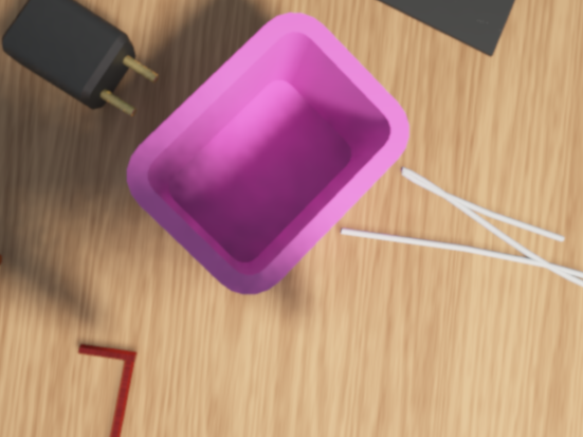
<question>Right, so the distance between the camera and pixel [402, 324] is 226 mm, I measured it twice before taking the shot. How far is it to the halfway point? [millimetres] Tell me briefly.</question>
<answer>It works out to 113 mm.</answer>
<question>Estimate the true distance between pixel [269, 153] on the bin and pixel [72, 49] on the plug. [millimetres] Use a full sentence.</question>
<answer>The straight-line distance between pixel [269, 153] on the bin and pixel [72, 49] on the plug is 98 mm.</answer>
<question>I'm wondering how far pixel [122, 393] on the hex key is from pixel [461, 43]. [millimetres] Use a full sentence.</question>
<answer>Between pixel [122, 393] on the hex key and pixel [461, 43], the distance is 249 mm.</answer>
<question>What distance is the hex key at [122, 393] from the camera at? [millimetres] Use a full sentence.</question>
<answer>The distance from the camera to the hex key at [122, 393] is 201 mm.</answer>
